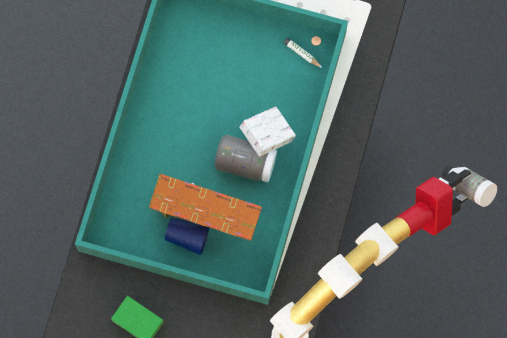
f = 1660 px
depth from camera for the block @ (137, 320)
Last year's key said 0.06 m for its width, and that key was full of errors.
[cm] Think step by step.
Real size ≈ 5.7 cm
Edges: (129, 332), (145, 308)
Size in pixels = sqrt((145 - 129)^2 + (332 - 308)^2) = 29 px
Distance = focal length * real size / size in pixels = 1660 * 5.7 / 29 = 326.3 cm
